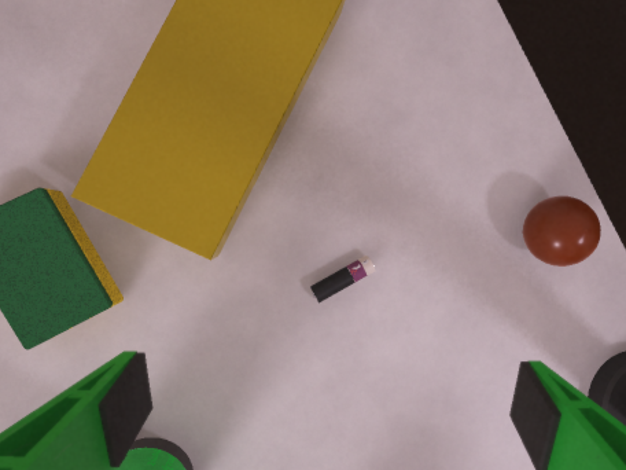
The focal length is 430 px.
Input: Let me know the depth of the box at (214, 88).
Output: 28.4 centimetres
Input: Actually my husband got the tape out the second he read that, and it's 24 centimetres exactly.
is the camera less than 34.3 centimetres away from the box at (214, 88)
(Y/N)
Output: Y
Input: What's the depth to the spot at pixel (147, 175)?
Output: 23.8 centimetres
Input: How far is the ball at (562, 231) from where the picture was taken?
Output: 25.6 centimetres
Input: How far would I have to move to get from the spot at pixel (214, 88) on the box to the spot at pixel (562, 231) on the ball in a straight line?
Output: 22.2 centimetres
